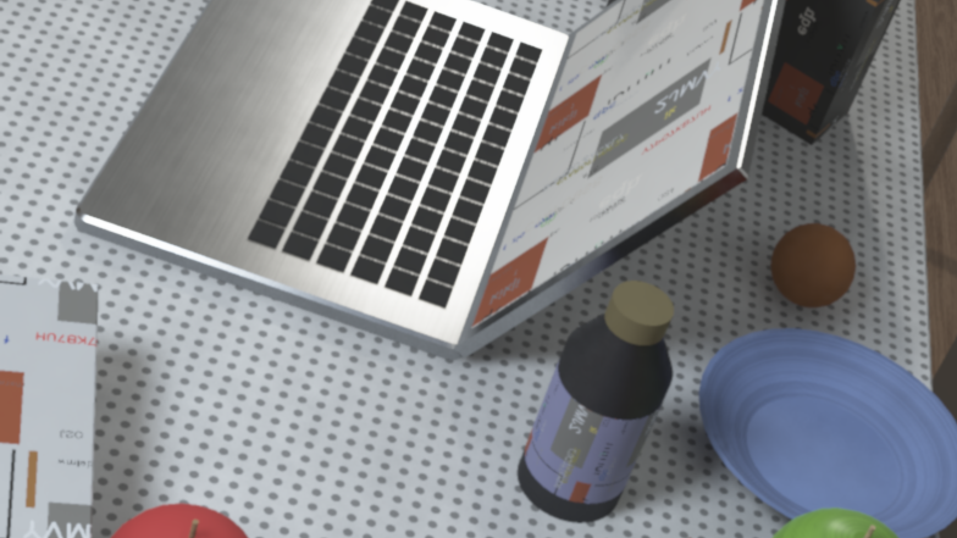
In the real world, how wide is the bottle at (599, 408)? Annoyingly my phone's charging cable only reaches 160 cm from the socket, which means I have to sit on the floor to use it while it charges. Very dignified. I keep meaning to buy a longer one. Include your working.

Distance from the camera: about 97.4 cm
Edge pixels: (550, 380), (653, 421)
Size in the image = sqrt((653 - 550)^2 + (421 - 380)^2) = 111 px
Focal length: about 2040 px
Actual size = distance from the camera * size in the image / focal length = 97.4 * 111 / 2040 = 5.3 cm
